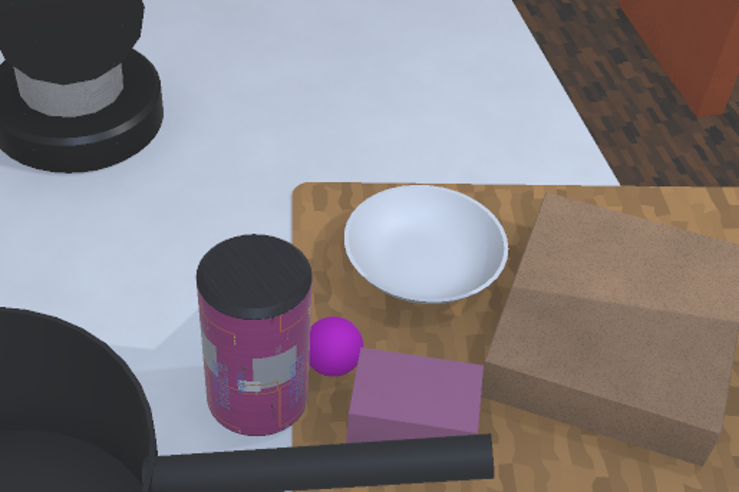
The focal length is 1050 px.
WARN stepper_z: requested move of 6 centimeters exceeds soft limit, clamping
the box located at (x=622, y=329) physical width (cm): 15
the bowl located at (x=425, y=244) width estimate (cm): 12
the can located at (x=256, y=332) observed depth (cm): 59
